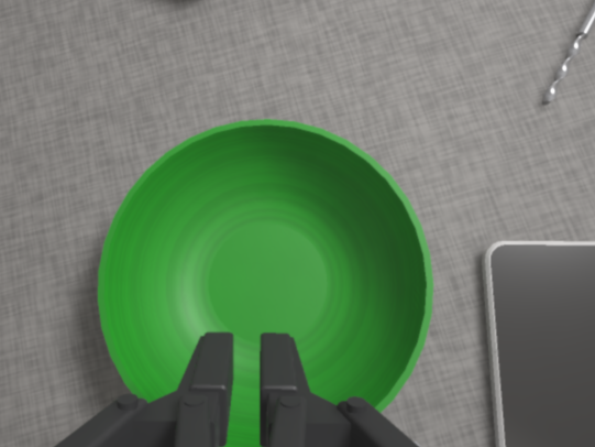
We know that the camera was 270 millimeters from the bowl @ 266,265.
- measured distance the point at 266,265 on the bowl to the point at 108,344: 89 millimeters
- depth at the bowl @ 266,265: 270 millimeters
